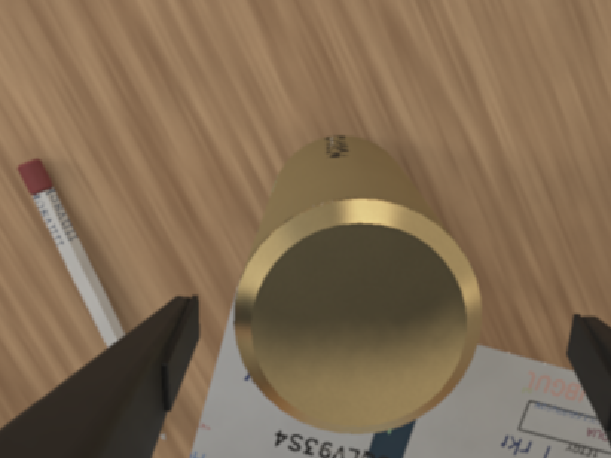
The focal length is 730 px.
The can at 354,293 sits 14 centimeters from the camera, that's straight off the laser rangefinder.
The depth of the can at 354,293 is 14 centimeters.
